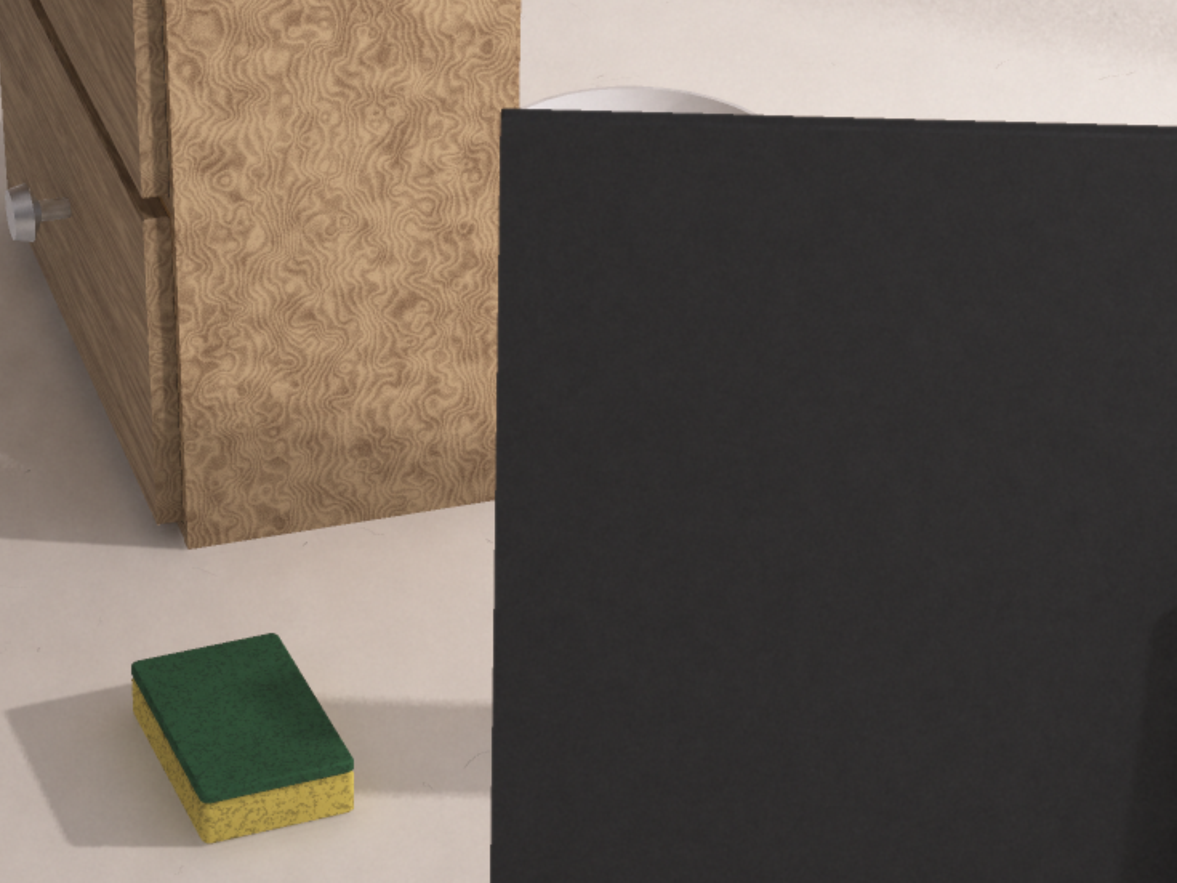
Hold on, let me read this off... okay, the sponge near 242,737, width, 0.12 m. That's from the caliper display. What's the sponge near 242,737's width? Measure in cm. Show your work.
Real span: about 12.0 cm (as stated)
So the width is 12.0 cm.
